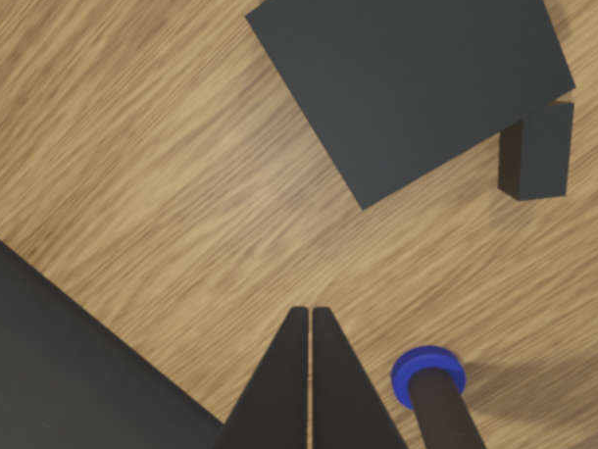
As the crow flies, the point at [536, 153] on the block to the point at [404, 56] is 17.2 cm.
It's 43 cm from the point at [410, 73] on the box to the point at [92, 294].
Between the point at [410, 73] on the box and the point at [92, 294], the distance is 43 cm.
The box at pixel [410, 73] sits 32.2 cm from the camera.
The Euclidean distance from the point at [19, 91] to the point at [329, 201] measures 33.7 cm.
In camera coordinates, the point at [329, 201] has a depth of 46.3 cm.
